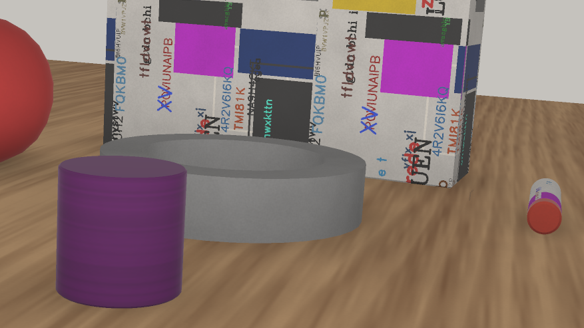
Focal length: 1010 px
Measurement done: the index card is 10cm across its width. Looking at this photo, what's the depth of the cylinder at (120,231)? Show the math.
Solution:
Actual span: about 3.6 cm
Edges: (56, 230), (183, 233)
Span in pixels = sqrt((183 - 56)^2 + (233 - 230)^2) = 127 px
Depth = focal length * actual span / span in pixels = 1010 * 3.6 / 127 = 28.6 cm
